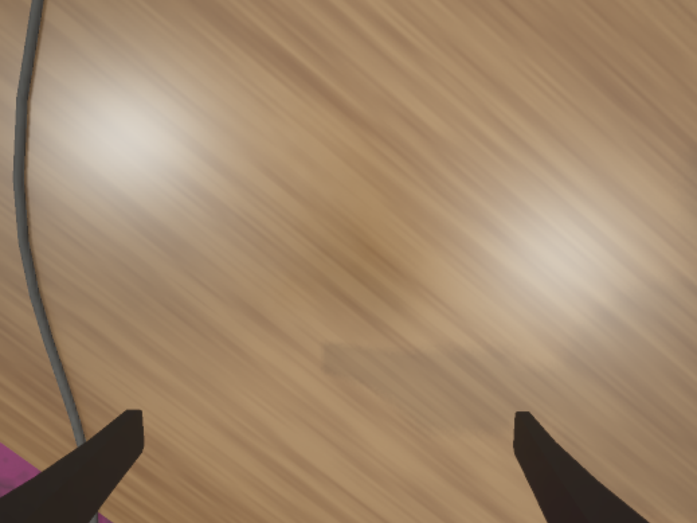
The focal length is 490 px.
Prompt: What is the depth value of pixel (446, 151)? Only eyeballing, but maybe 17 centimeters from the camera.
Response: 18 centimeters

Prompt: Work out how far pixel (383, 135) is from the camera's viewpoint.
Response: 18 centimeters

